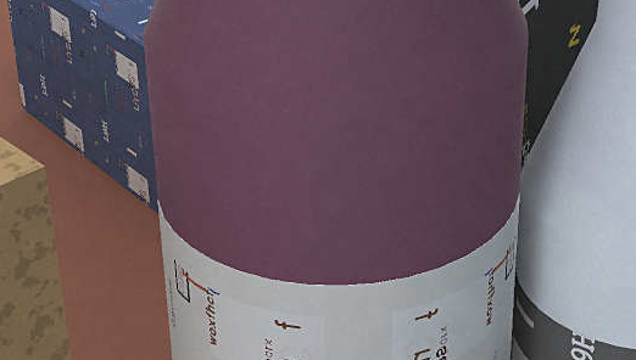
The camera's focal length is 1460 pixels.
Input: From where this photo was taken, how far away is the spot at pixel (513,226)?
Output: 29.8 cm
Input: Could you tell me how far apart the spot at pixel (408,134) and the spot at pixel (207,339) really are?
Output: 6.7 cm
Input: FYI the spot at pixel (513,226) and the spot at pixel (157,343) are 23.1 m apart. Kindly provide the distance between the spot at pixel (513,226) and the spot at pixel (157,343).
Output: 23.1 m can't be right. It looks like about 23.1 cm.
